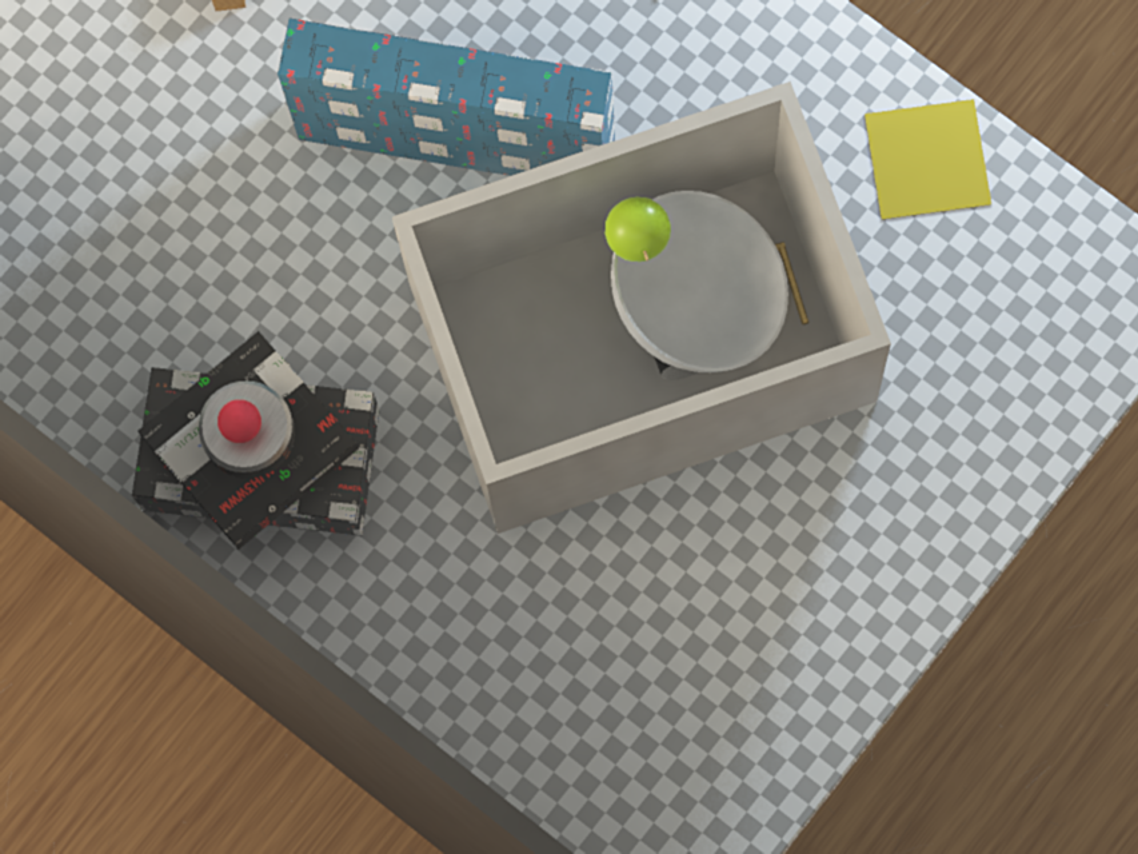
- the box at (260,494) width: 0.15 m.
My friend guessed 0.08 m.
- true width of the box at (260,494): 0.15 m.
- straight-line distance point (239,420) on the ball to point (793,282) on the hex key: 0.56 m.
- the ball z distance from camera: 3.22 m.
